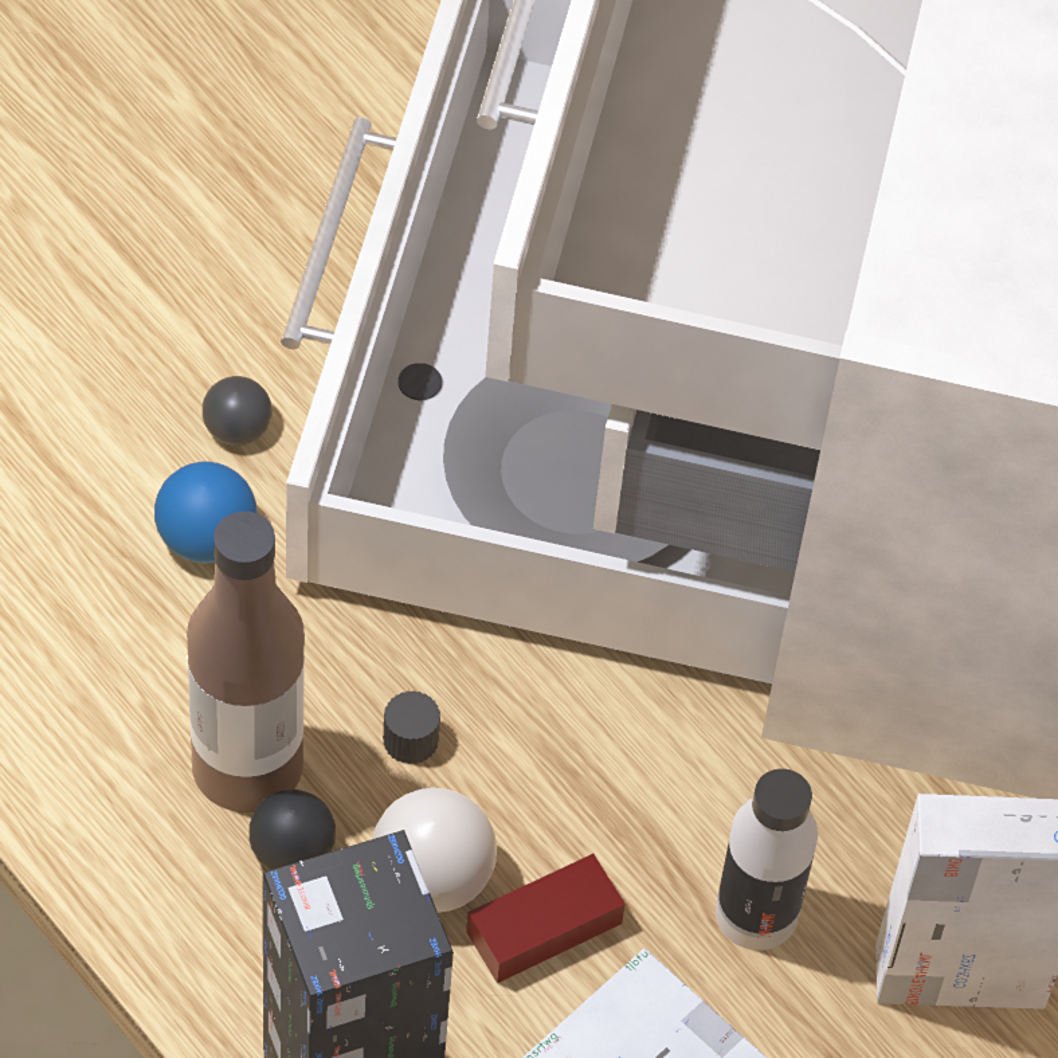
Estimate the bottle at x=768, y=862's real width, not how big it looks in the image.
about 0.04 m
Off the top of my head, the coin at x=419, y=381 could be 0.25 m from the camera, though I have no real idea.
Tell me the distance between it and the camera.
about 2.26 m
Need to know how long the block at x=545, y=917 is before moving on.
about 0.08 m
